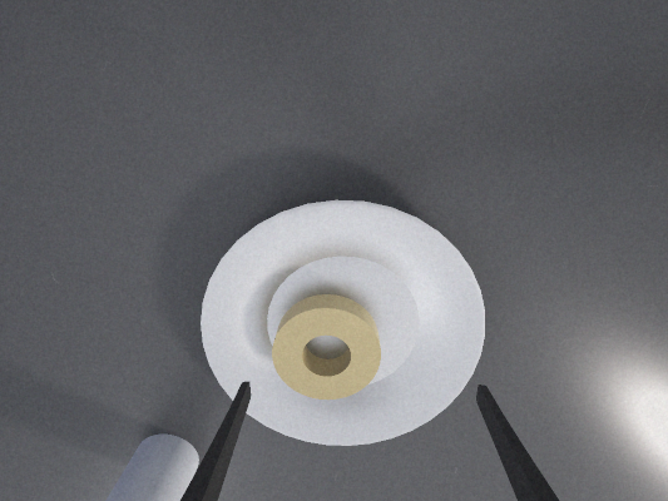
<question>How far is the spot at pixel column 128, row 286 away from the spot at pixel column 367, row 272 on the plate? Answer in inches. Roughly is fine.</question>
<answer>6 inches</answer>
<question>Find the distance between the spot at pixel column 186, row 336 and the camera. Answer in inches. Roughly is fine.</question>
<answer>11 inches</answer>
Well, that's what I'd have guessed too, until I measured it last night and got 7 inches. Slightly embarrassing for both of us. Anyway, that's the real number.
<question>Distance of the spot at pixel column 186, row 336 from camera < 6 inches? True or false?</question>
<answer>false</answer>
